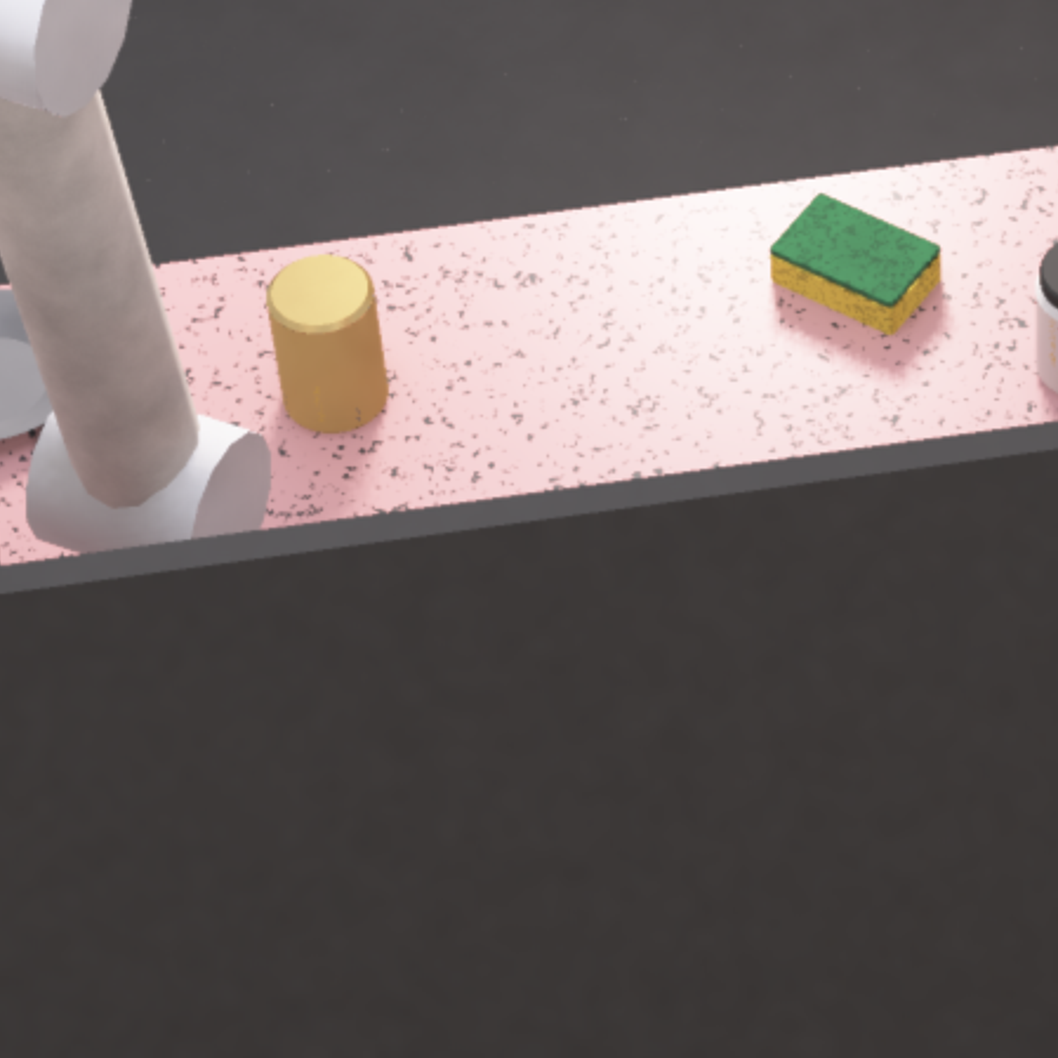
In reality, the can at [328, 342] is 0.07 m wide.
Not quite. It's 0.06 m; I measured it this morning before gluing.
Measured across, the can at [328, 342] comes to 0.06 m.
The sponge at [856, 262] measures 0.06 m across.
